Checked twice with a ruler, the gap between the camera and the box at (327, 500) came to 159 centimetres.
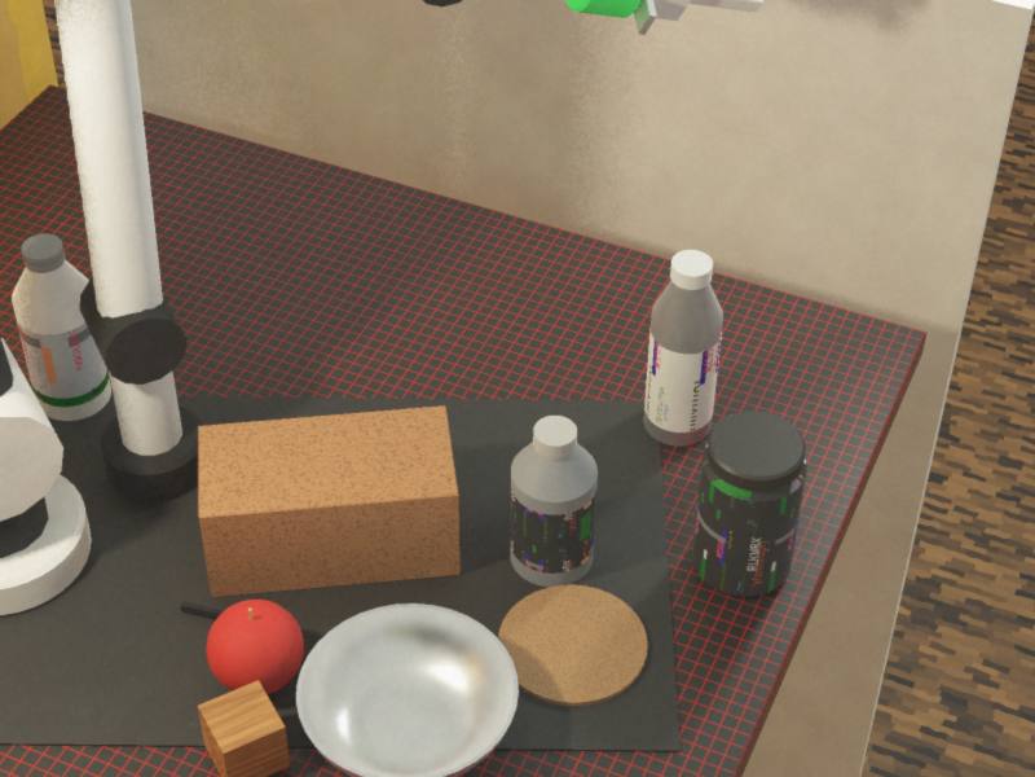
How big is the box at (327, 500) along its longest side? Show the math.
Distance = 159.0 cm, as given
Edges: (200, 512), (457, 488)
Size in the image = √((457 − 200)² + (512 − 488)²) = 258 px
Focal length ≈ 1890 px
Actual size = distance × size in the image ÷ focal length = 159.0 × 258 ÷ 1890 = 21.7 cm
